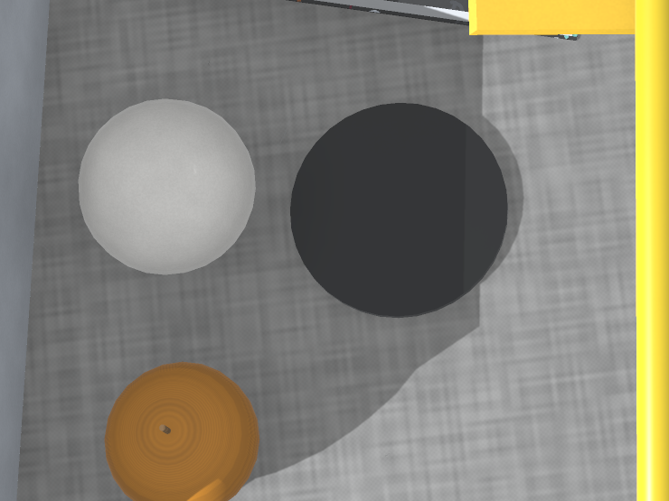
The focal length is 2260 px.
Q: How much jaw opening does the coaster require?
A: approximately 92 mm
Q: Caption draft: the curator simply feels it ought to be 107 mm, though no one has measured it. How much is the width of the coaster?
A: approximately 92 mm
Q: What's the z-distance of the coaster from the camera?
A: approximately 959 mm
